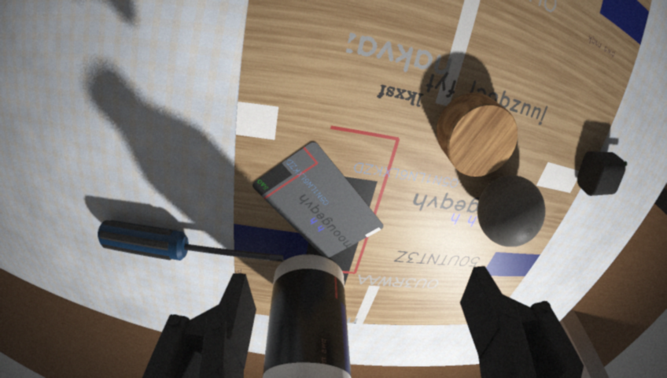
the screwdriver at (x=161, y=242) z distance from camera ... 21 cm
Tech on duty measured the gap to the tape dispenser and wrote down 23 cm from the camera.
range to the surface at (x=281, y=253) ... 25 cm
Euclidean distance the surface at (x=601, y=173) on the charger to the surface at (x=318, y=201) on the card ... 22 cm
